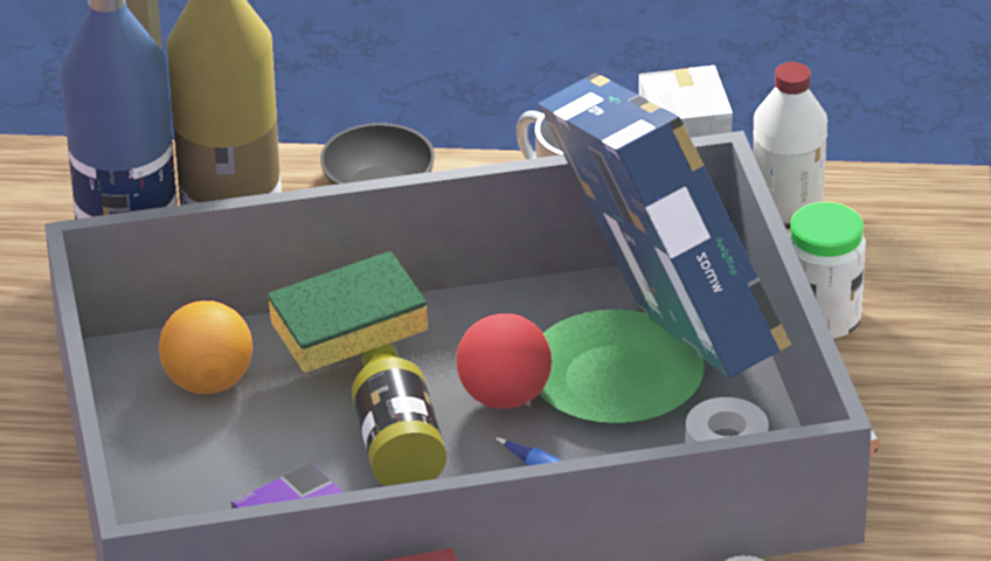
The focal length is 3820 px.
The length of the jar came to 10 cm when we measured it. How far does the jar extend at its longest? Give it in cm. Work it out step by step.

Real size ~ 10.0 cm (your figure)
Answer: 10.0 cm
